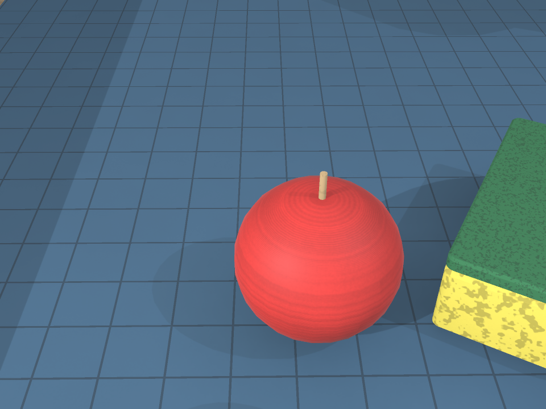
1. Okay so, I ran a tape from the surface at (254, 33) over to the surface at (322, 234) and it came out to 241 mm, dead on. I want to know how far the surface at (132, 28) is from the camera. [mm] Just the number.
393
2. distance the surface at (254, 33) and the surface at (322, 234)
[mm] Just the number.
241
